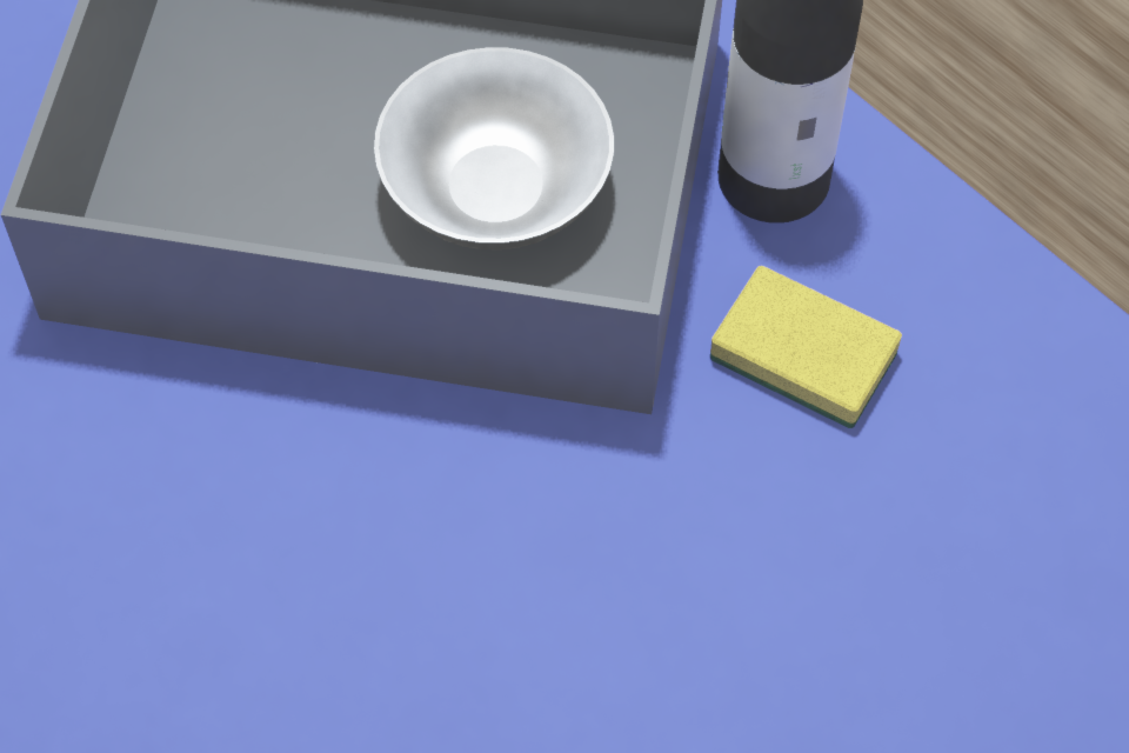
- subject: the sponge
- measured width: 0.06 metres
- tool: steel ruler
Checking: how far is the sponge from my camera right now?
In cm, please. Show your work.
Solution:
Actual size ~ 6.0 cm (from the question)
Endpoints: (781, 393), (828, 298)
Apparent size = sqrt((828 - 781)**2 + (393 - 298)**2) = 106 px
Focal length ~ 2260 px
Depth = focal length * actual size / apparent size = 2260 * 6.0 / 106 = 127.9 cm
